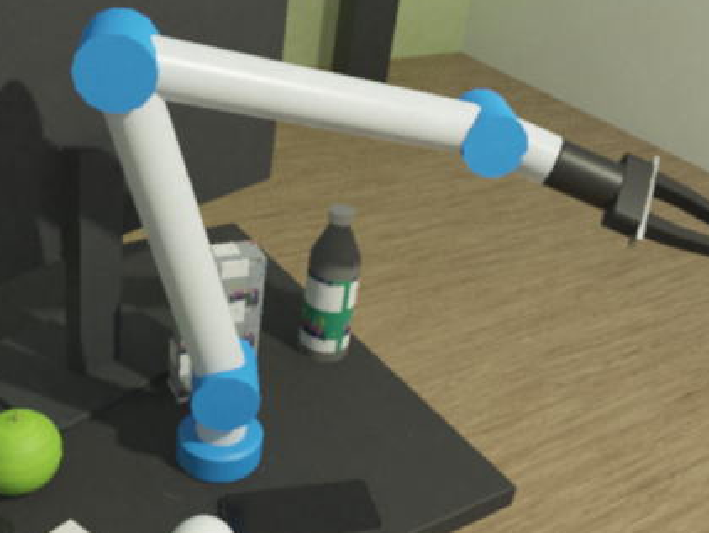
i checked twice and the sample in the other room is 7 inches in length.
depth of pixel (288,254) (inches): 104.9
